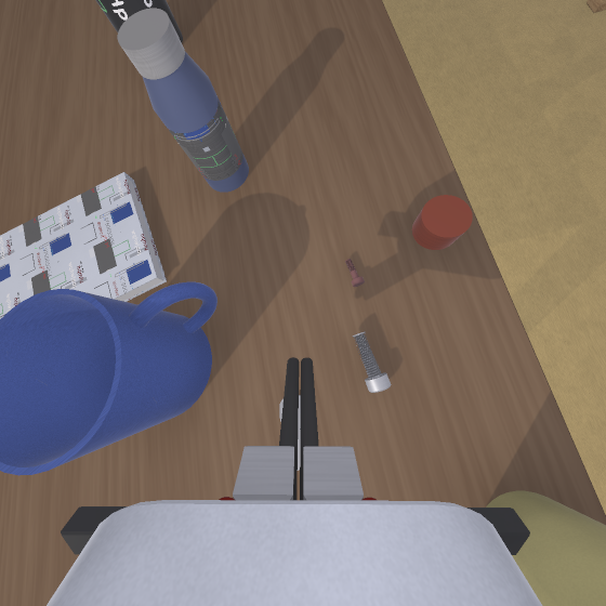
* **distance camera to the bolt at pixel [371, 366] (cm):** 15.3
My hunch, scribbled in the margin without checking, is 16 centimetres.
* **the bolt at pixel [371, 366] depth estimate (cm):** 15.3
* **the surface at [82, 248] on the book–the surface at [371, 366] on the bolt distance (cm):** 26.9
